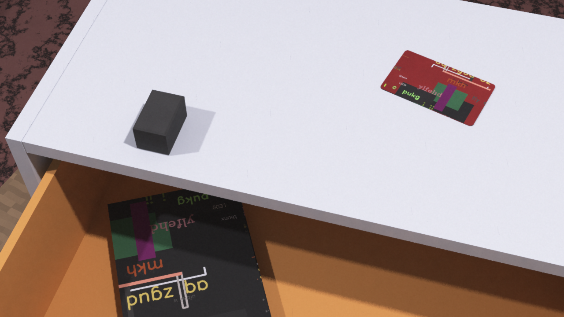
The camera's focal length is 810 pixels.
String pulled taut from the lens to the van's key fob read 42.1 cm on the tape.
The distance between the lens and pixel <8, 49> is 241.6 cm.
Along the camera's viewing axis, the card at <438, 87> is 69.8 cm out.
